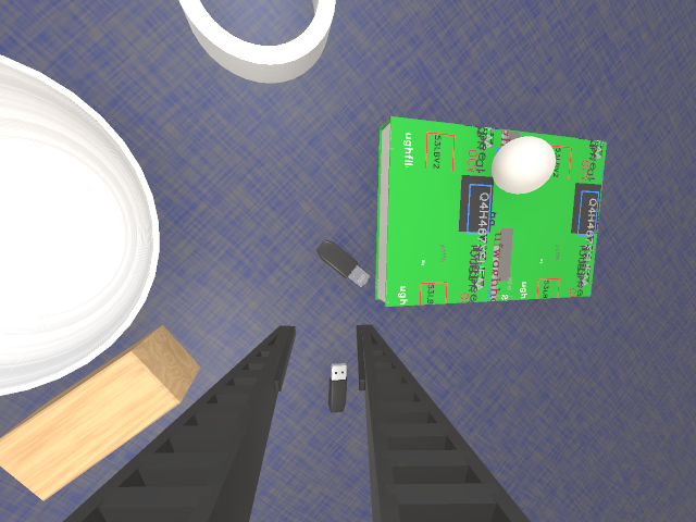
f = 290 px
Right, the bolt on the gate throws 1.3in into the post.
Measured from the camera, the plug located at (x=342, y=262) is 8.6in away.
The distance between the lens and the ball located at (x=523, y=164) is 7.6in.
